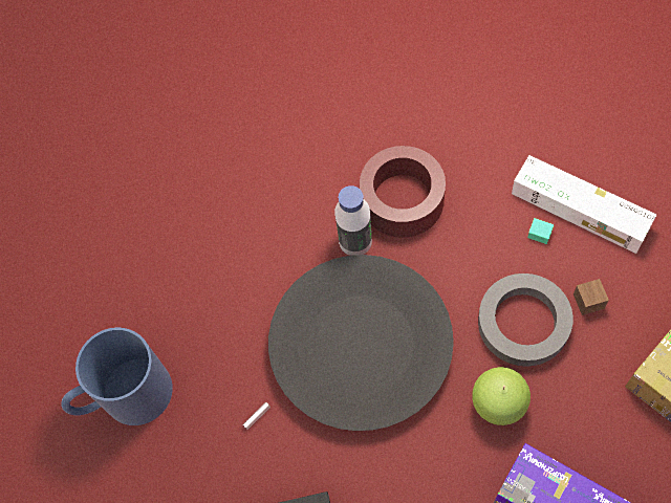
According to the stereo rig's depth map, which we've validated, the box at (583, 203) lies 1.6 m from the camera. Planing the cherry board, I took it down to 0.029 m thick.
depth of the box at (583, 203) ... 1.6 m
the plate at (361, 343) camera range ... 1.6 m
